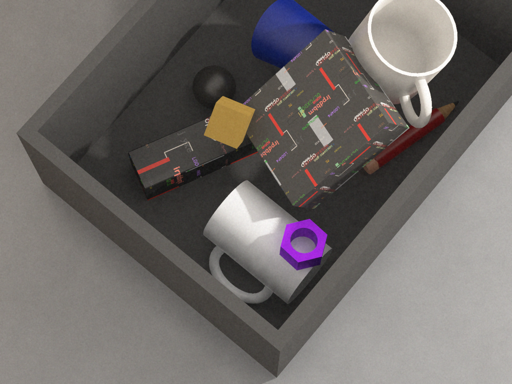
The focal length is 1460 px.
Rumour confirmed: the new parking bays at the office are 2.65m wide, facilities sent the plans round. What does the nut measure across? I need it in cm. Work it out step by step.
Depth ≈ 132.0 cm
Edges: (282, 239), (323, 249)
Size in pixels = √((323 − 282)² + (249 − 239)²) = 42 px
True size = depth × size in pixels / focal length = 132.0 × 42 / 1460 = 3.8 cm
